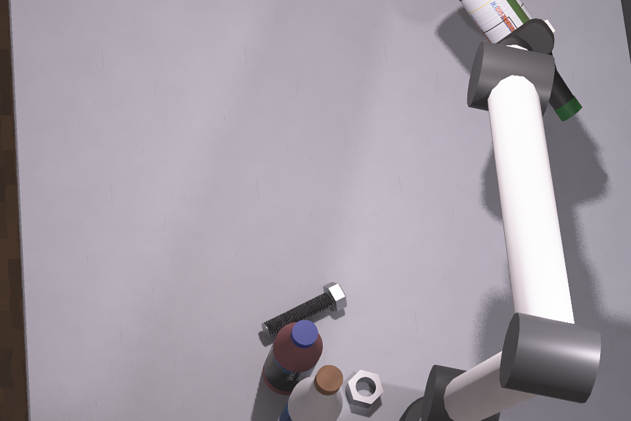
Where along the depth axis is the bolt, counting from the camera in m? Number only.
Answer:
2.61
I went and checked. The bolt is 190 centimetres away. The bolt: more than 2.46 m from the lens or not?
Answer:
no
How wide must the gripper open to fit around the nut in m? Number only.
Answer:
0.04
